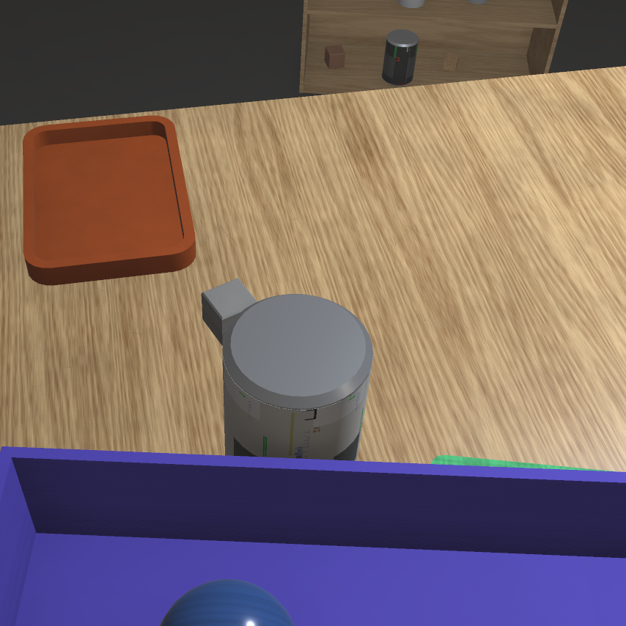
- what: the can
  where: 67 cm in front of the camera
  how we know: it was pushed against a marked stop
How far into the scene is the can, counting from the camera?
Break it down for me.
Distance from the camera ≈ 67.0 cm, as given
Answer: 67.0 cm
